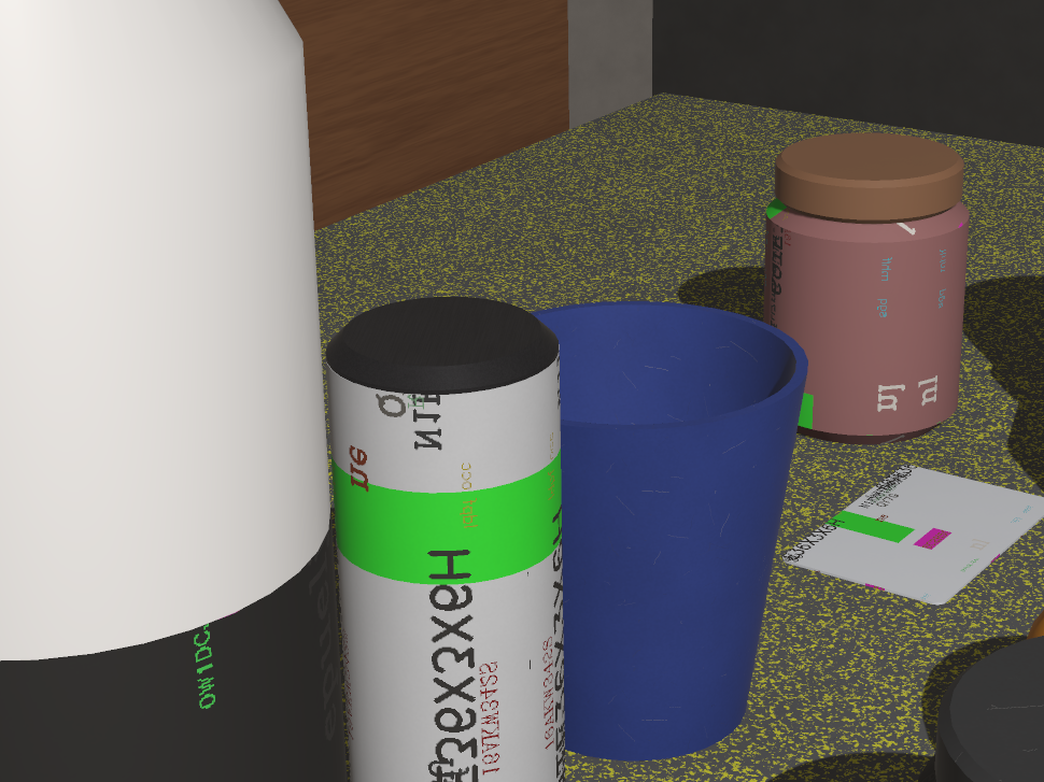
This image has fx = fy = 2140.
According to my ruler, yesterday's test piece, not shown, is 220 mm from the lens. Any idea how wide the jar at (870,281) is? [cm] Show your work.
Depth ≈ 73.5 cm
Edge pixels: (764, 283), (963, 293)
Apparent size = sqrt((963 - 764)^2 + (293 - 283)^2) = 199 px
Real size = depth * apparent size / focal length = 73.5 * 199 / 2140 = 6.8 cm
